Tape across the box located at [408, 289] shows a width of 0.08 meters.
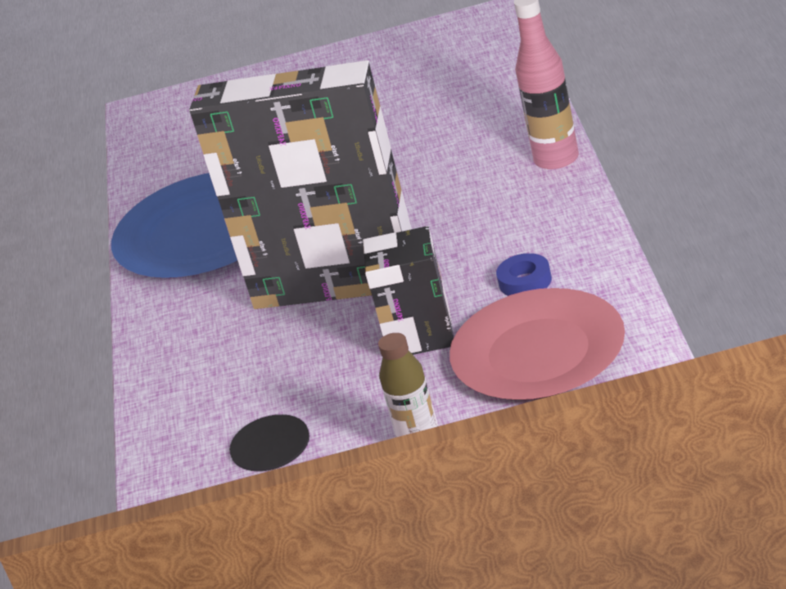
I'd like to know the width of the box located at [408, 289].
0.08 meters.
